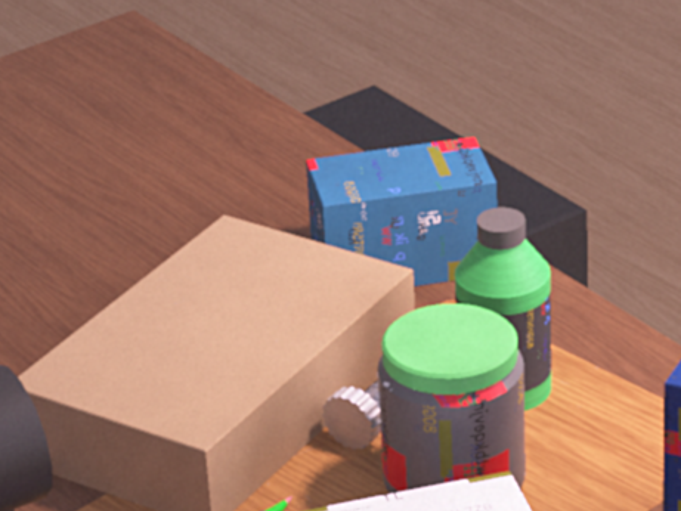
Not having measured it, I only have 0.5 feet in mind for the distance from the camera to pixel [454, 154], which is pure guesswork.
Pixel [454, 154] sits 6.7 feet from the camera.
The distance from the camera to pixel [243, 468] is 6 feet.
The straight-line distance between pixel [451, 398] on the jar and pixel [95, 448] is 0.8 feet.
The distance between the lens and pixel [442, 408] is 5.8 feet.
